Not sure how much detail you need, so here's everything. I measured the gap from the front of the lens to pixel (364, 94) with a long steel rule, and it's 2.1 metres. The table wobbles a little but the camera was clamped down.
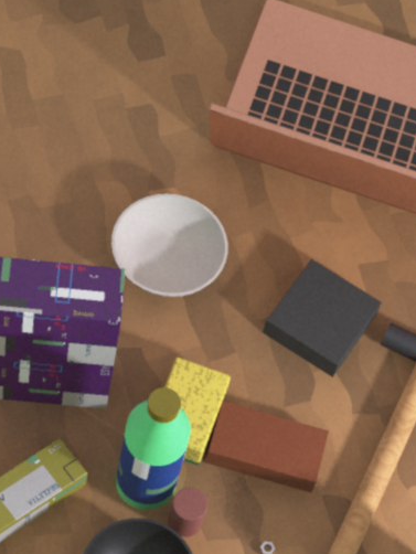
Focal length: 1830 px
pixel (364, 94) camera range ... 2.1 metres
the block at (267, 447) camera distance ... 1.86 metres
